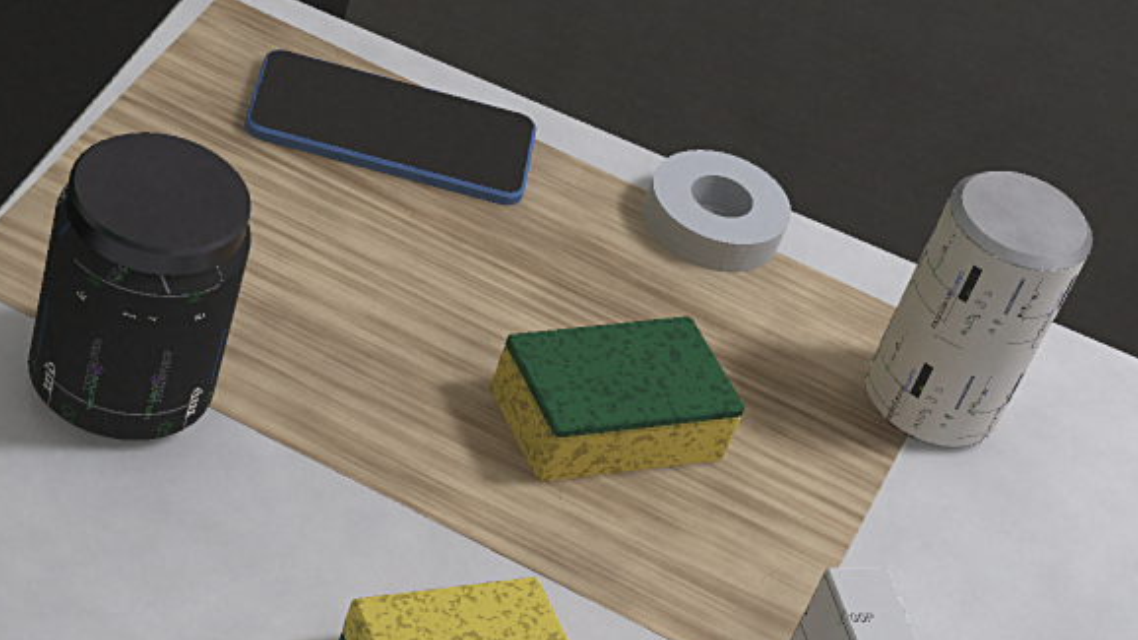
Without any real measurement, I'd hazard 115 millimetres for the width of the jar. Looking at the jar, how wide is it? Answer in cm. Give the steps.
Distance ≈ 120.7 cm
Edges: (45, 267), (234, 305)
Size in pixels = sqrt((234 - 45)^2 + (305 - 267)^2) = 193 px
Focal length ≈ 2830 px
Physical size = distance * size in pixels / focal length = 120.7 * 193 / 2830 = 8.2 cm
